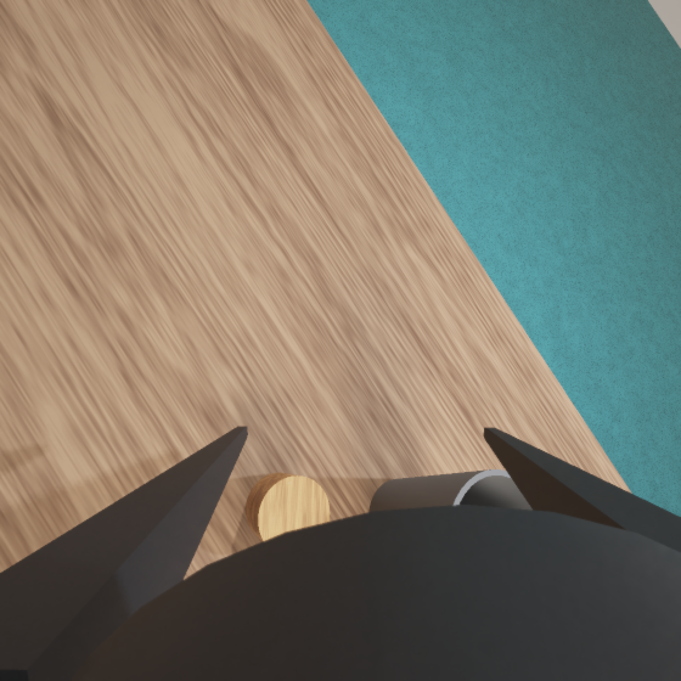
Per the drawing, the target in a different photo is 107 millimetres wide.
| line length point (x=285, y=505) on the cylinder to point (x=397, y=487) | 83 millimetres |
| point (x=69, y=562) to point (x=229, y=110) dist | 349 millimetres |
